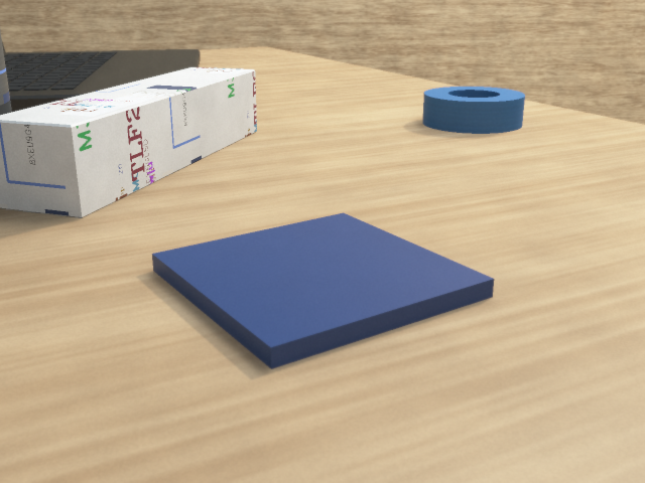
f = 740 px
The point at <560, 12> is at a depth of 2400 millimeters.
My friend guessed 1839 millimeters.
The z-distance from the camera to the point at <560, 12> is 2400 millimeters.
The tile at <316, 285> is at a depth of 214 millimeters.
